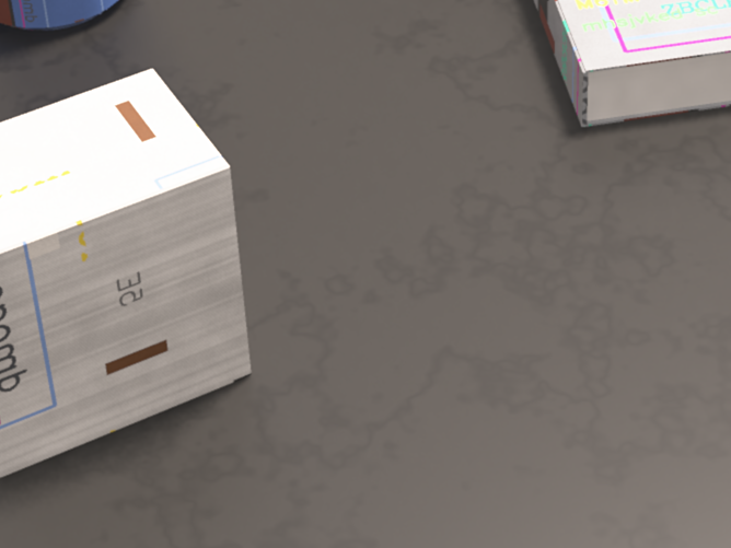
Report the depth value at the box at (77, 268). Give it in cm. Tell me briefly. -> The depth of the box at (77, 268) is 77.6 centimetres.
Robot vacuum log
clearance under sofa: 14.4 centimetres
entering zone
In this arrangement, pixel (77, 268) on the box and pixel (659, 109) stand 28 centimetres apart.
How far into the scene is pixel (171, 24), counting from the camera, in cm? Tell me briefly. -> Pixel (171, 24) sits 101.5 centimetres from the camera.
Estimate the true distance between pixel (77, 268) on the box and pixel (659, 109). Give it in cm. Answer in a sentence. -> The direct distance between pixel (77, 268) on the box and pixel (659, 109) works out to 28 centimetres.
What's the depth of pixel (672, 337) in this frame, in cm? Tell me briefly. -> The scene depth at pixel (672, 337) is 86.7 centimetres.
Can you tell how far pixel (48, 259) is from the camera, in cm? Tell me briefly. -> Measured from the camera, pixel (48, 259) is 77.9 centimetres away.
